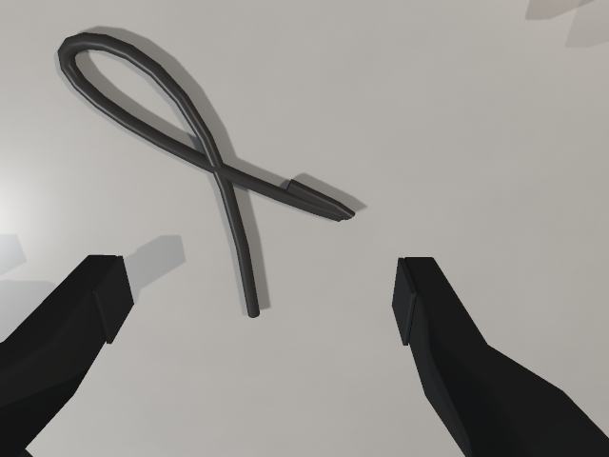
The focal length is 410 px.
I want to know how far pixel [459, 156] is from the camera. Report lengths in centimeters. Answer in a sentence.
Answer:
I'd say 19.8 cm.
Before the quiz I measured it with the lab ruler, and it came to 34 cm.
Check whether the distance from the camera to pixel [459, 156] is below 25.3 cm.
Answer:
no
